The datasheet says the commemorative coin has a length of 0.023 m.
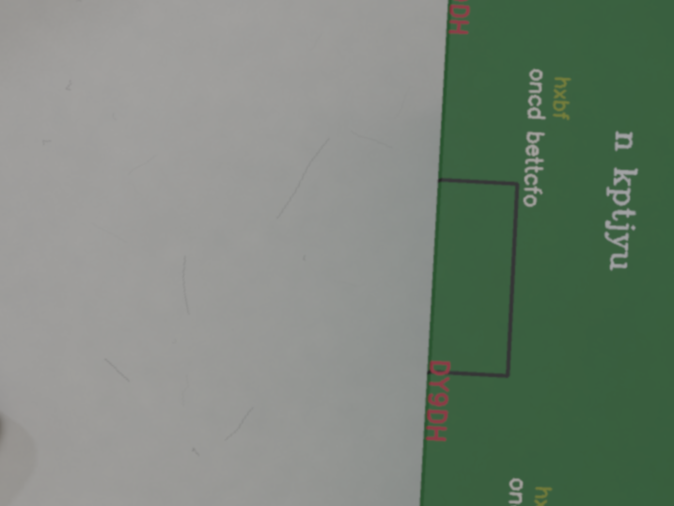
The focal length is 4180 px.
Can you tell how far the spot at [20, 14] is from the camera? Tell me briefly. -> Roughly 0.961 m from the viewpoint.
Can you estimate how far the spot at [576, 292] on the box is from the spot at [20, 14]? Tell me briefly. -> About 0.172 m.
